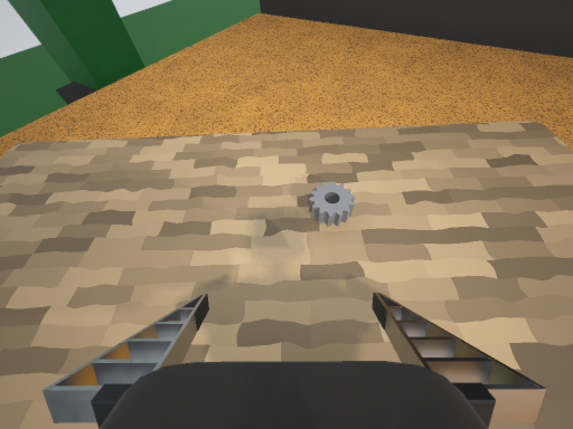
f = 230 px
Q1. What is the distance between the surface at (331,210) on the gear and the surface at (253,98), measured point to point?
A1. roughly 24.7 centimeters

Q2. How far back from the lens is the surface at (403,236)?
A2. roughly 20.1 centimeters

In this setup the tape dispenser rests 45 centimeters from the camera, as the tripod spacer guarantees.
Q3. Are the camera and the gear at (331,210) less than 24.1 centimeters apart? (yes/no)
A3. yes

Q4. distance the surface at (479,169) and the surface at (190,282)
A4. roughly 30.7 centimeters

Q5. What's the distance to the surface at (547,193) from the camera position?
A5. roughly 22.1 centimeters

